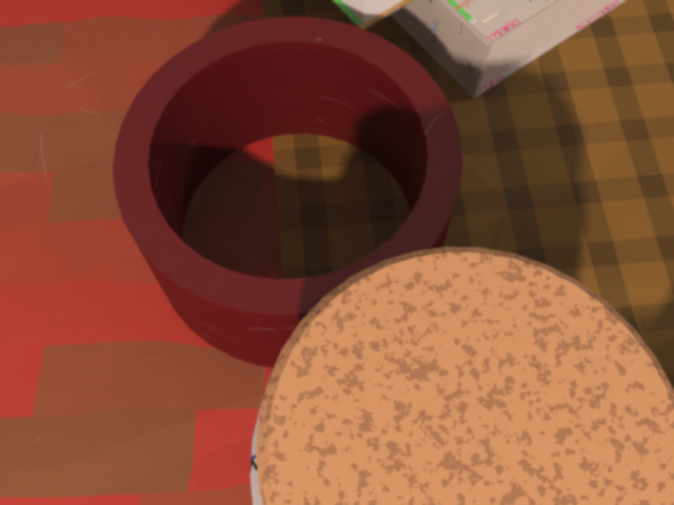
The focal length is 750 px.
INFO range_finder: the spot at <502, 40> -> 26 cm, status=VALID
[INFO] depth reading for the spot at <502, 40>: 26 cm
